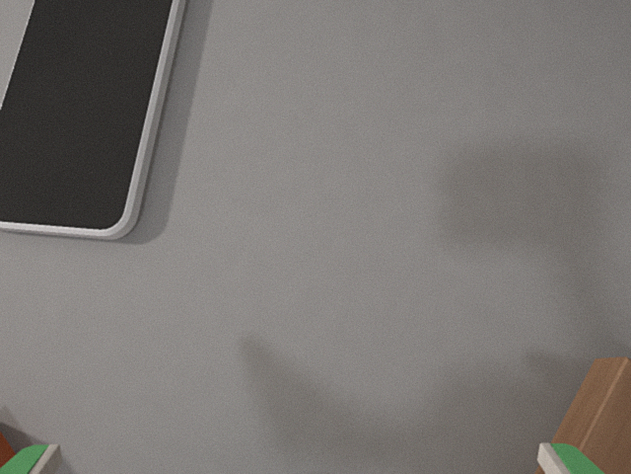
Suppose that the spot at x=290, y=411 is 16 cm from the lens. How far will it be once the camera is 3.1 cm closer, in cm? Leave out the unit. 12.9
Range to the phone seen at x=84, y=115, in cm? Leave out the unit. 19.5
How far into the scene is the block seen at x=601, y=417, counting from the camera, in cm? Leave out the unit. 12.6
